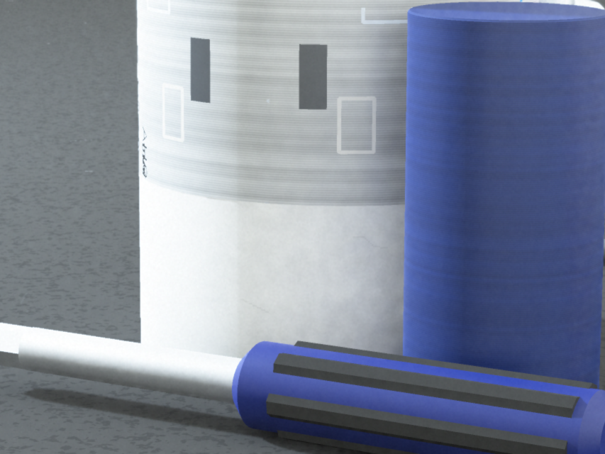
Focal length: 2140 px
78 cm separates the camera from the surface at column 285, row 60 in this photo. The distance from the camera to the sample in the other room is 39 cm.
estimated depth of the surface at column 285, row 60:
78 cm.
